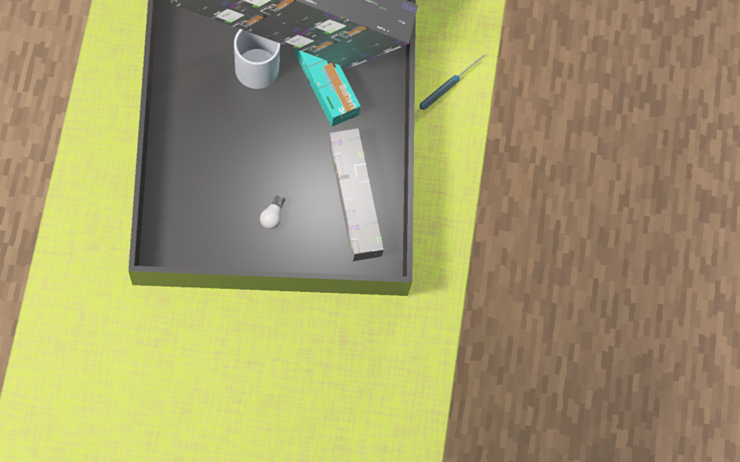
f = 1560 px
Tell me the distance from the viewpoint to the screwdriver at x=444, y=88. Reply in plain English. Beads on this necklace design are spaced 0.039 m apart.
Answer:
About 2.36 m.
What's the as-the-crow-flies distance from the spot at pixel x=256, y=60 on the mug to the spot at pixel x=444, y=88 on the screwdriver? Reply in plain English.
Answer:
I get 0.29 m.
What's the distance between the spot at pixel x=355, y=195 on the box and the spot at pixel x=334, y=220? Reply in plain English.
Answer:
My estimate is 0.06 m.
